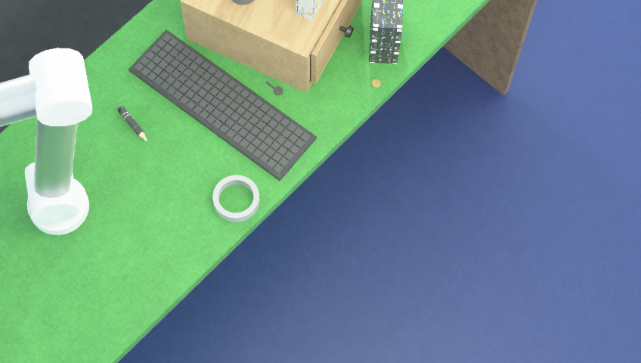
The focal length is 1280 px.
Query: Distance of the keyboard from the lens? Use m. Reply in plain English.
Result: Depth: 2.84m.
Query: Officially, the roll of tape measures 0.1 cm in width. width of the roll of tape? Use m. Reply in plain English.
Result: About 0.1m, going by the photo. Is 0.1 cm a typo?
